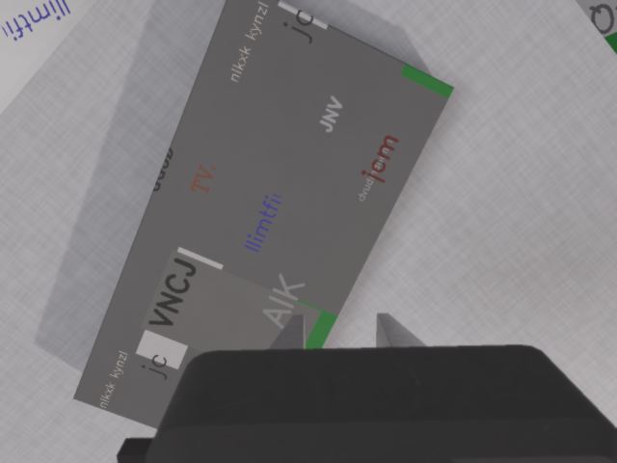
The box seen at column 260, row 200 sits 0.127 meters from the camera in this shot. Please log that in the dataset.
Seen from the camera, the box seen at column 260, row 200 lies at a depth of 0.127 meters.
